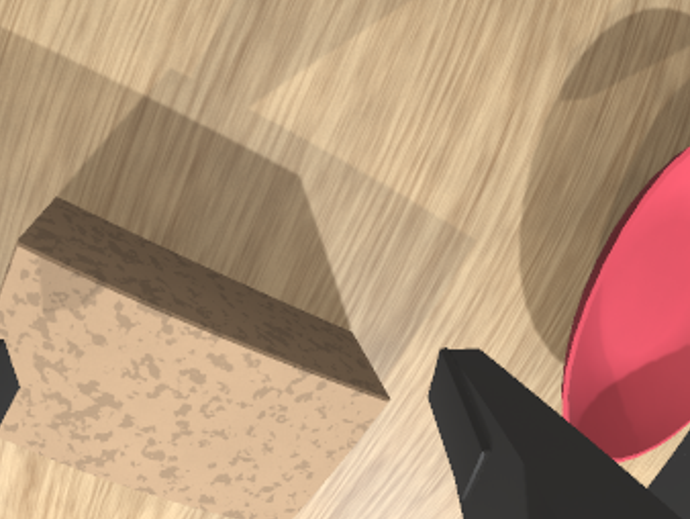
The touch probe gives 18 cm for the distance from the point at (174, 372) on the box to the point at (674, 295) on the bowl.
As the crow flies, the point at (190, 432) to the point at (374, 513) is 10 cm.
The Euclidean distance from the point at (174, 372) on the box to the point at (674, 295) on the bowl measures 18 cm.
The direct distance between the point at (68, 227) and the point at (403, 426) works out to 12 cm.
